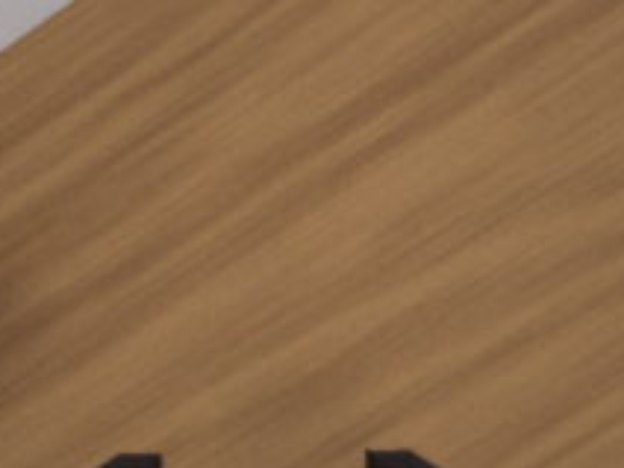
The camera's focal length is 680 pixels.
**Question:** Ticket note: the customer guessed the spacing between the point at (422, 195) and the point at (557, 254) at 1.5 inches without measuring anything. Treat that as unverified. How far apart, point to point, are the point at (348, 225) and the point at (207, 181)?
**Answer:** Around 1.7 inches

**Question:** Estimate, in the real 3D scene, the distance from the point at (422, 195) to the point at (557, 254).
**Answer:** Around 1.8 inches

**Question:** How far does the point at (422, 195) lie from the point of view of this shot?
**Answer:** Around 8 inches

